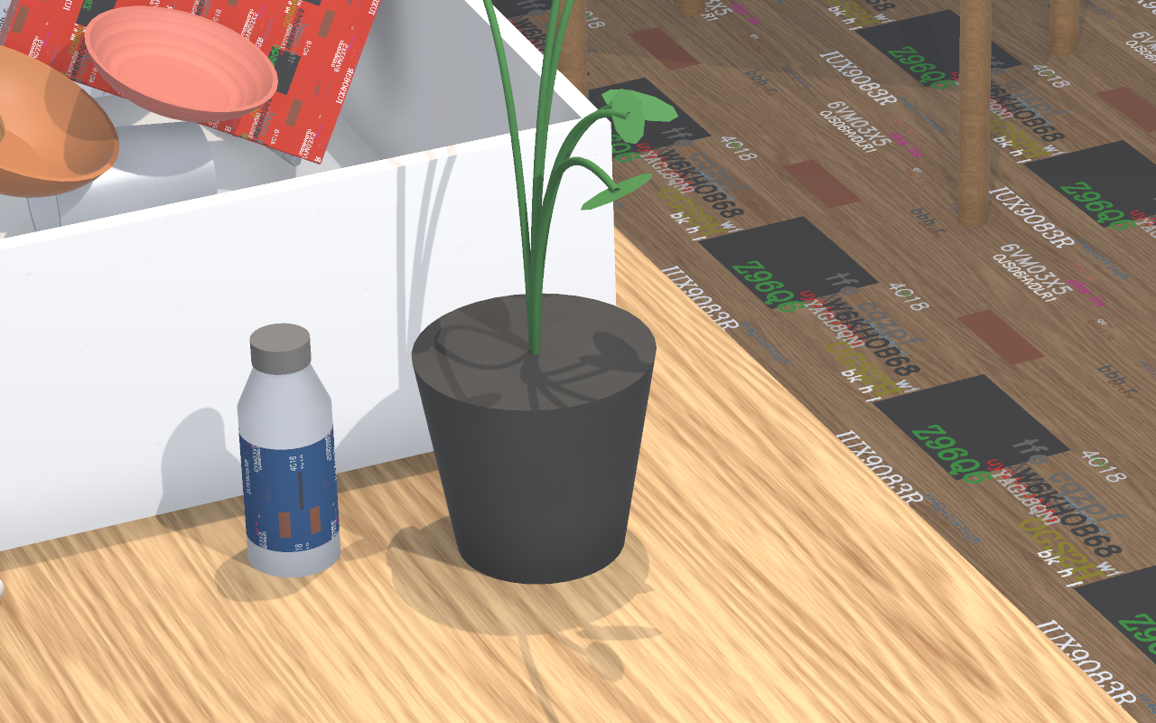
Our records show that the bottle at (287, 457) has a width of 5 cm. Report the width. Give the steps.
Physical span = 5.0 cm (given)
No estimate is needed, so the answer is 5.0 cm.
